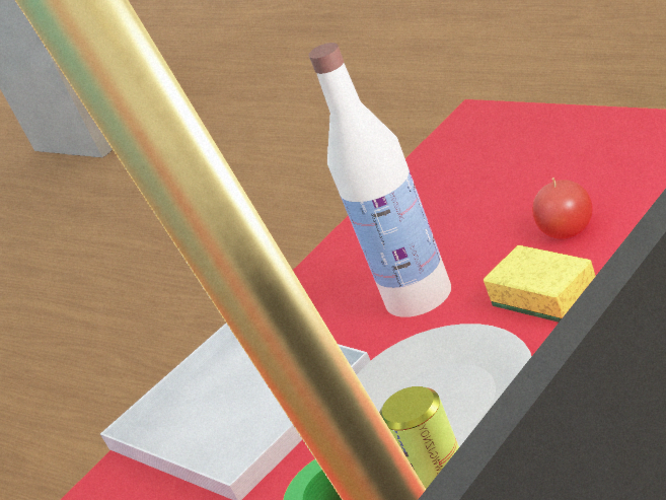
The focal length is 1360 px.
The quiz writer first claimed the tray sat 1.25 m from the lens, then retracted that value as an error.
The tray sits 1.42 m from the camera.
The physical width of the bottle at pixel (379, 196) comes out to 0.07 m.
